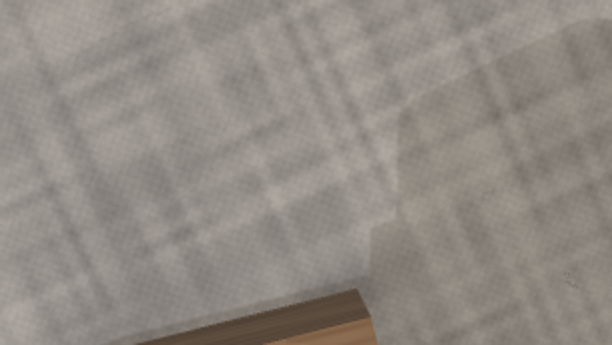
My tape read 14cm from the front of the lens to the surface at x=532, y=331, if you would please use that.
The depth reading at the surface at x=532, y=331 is 14cm.
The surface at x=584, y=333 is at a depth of 14cm.
